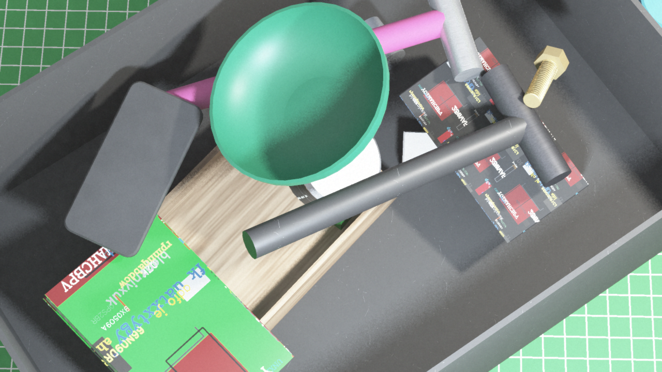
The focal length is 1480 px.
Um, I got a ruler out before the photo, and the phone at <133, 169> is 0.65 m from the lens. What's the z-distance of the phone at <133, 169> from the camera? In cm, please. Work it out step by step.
Distance from the camera = 65.0 cm, as given
So the depth is 65.0 cm.
